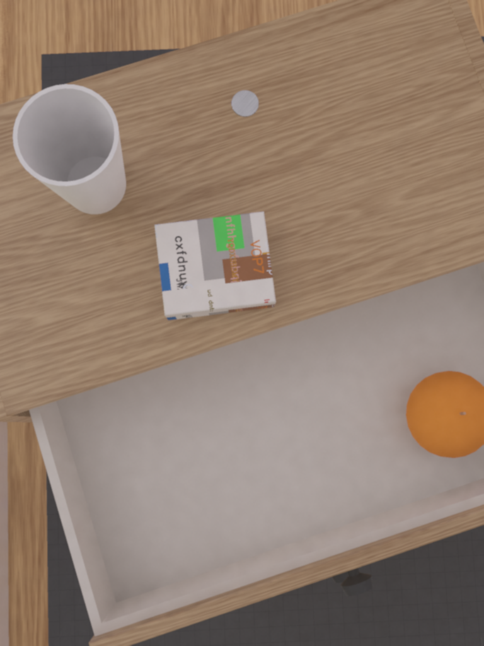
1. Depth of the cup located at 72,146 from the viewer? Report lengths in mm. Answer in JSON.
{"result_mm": 623}
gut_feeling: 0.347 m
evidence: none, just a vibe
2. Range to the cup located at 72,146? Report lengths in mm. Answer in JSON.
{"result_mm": 623}
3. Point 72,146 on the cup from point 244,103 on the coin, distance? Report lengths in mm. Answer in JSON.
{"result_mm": 147}
